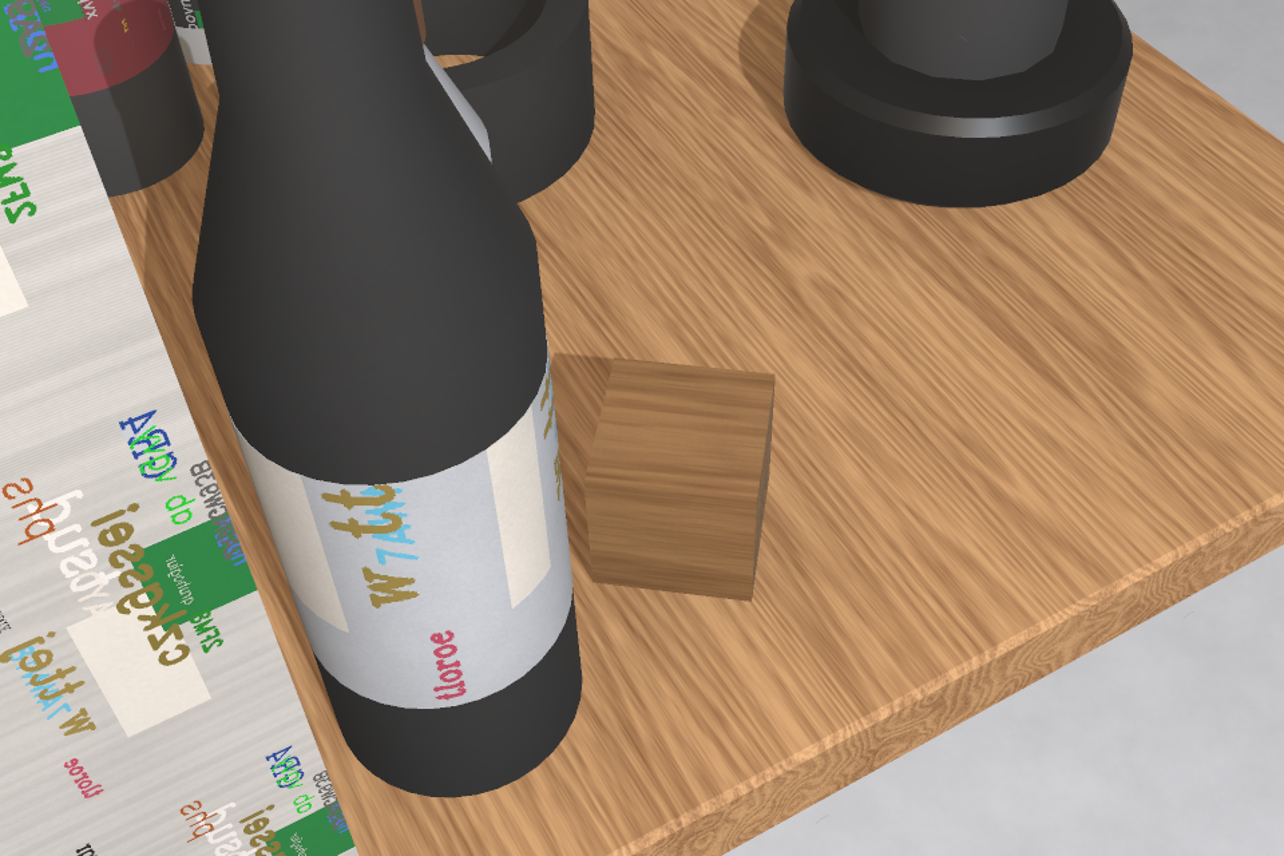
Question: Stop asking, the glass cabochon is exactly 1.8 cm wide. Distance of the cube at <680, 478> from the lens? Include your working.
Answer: True size: about 4.2 cm
Edge pixels: (589, 466), (767, 488)
Size in the image = sqrt((767 - 589)^2 + (488 - 466)^2) = 179 px
Focal length: about 1510 px
Depth = focal length * true size / size in the image = 1510 * 4.2 / 179 = 35.4 cm
